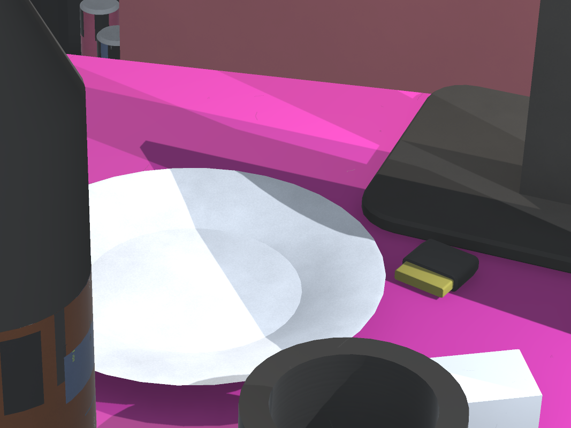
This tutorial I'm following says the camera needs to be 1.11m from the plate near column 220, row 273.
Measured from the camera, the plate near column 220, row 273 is 1.01m away.
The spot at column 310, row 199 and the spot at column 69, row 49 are 1.65m apart.
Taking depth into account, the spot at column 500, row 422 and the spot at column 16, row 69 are 0.34m apart.
